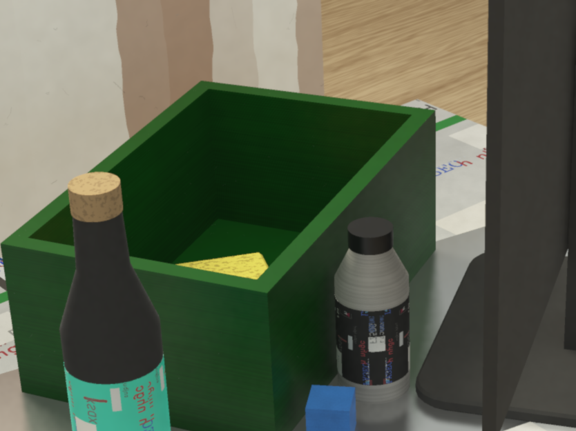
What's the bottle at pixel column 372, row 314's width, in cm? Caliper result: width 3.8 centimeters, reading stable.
3.8 centimeters
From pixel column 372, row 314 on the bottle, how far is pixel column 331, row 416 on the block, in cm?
5.7 centimeters
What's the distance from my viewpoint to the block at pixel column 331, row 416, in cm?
85.4 centimeters
